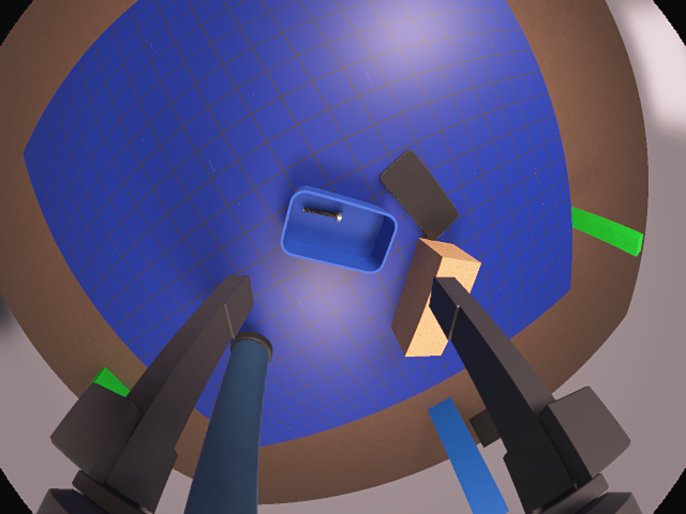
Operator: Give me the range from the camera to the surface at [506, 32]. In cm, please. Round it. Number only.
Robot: 29
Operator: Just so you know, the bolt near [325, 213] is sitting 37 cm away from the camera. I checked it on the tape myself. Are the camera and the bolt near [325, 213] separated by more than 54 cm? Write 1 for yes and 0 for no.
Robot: 0
